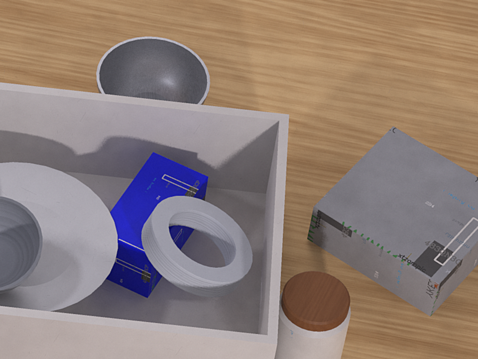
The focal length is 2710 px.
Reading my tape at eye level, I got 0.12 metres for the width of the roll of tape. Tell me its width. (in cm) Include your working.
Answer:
Actual size = 12.0 cm (as stated)
So the width is 12.0 cm.
